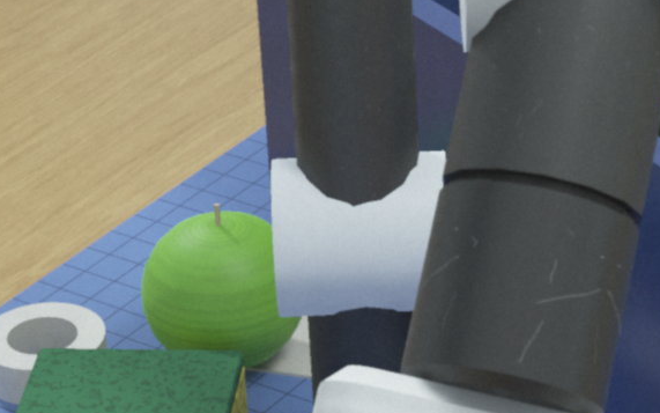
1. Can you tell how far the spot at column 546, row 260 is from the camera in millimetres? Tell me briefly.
Depth: 609 mm.
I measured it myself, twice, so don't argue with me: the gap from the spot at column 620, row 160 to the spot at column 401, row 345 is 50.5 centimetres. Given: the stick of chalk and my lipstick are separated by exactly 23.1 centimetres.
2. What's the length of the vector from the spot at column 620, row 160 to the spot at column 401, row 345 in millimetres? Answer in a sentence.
No need to estimate: it's 505 mm.
